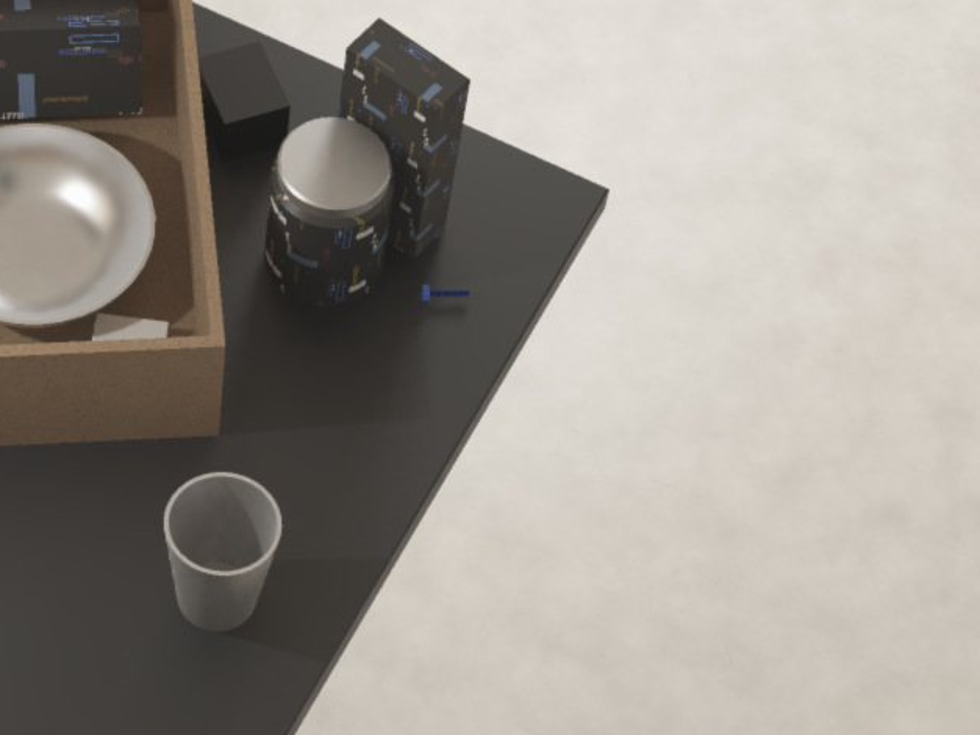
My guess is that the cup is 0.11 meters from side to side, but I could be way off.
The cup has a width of 0.08 meters.
